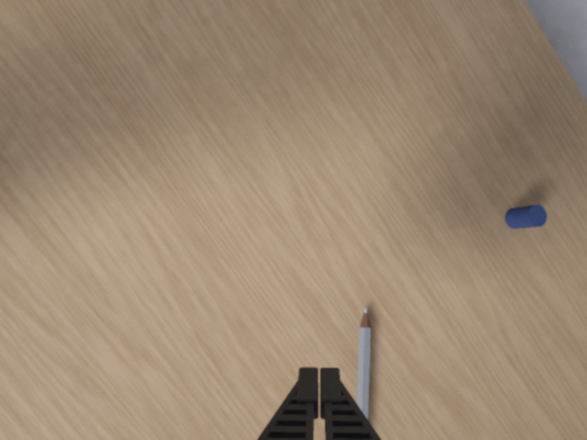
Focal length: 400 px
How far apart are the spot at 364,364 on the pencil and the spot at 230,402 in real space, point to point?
~91 millimeters
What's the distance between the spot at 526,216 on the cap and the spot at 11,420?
~358 millimeters
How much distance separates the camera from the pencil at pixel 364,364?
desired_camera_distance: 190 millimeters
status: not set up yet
~269 millimeters
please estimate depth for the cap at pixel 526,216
~295 millimeters
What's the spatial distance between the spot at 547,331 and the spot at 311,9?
~313 millimeters
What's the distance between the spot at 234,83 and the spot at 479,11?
~219 millimeters
